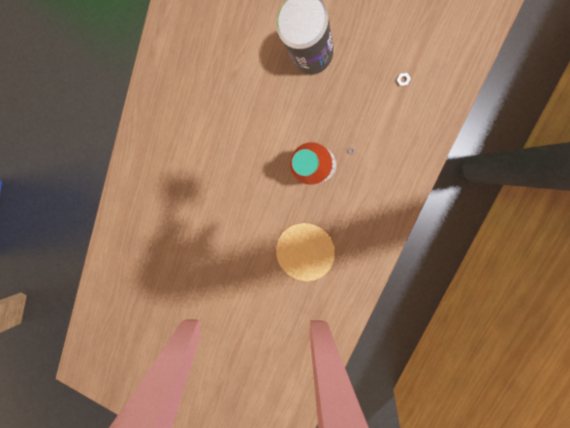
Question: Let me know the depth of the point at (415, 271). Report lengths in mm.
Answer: Approximately 1130 millimeters.

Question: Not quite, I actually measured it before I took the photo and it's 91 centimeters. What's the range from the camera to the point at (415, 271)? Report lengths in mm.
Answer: 910 millimeters.

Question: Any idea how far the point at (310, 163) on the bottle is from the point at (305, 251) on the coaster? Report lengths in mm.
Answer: 183 millimeters

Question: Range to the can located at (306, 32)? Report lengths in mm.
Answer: 325 millimeters.

